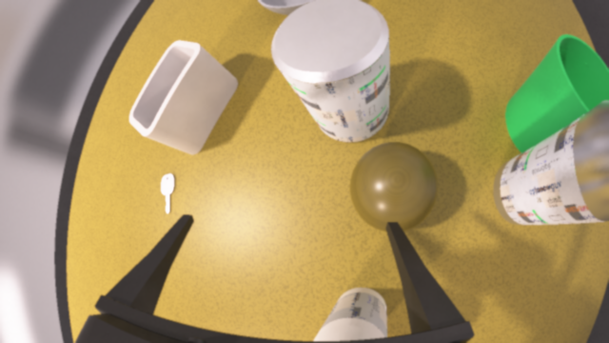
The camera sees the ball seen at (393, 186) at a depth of 13.6 cm.
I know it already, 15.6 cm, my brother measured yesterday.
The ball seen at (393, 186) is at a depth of 15.6 cm.
